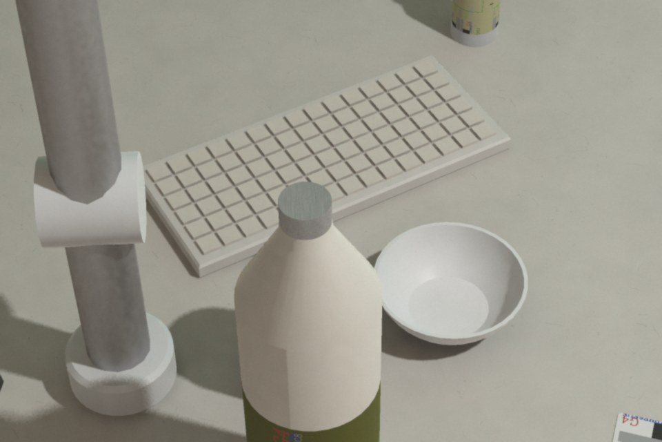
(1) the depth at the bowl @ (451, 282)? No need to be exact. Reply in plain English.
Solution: The camera sees the bowl @ (451, 282) at a depth of 119 centimetres.
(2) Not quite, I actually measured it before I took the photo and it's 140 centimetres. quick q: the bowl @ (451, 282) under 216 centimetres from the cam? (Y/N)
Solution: Y
